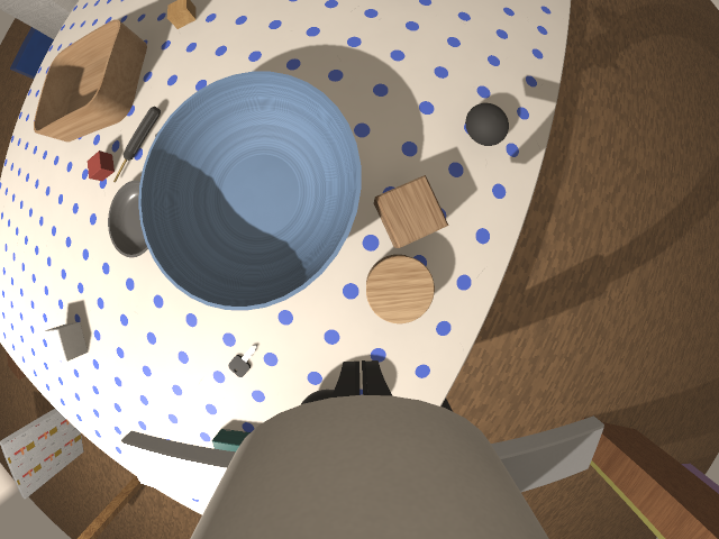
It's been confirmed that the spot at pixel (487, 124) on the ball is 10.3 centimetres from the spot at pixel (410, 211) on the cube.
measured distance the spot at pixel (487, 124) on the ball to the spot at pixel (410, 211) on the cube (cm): 10.3
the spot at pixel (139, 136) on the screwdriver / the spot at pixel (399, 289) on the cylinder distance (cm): 31.2
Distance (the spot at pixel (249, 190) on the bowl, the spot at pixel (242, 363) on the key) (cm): 16.6
